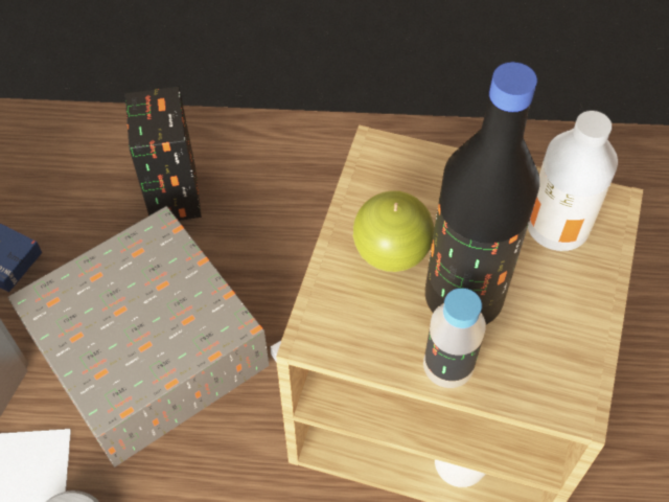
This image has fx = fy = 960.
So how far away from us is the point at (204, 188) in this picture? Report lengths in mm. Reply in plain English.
The z-distance from the camera to the point at (204, 188) is 1330 millimetres.
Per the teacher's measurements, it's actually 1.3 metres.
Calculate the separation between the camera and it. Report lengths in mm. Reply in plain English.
In camera coordinates, the point at (204, 188) has a depth of 1300 millimetres.
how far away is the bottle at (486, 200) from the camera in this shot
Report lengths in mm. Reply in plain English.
The depth at the bottle at (486, 200) is 711 millimetres.
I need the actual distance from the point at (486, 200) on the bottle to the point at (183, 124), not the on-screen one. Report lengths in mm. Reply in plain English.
A straight line from the point at (486, 200) on the bottle to the point at (183, 124) would be 540 millimetres long.
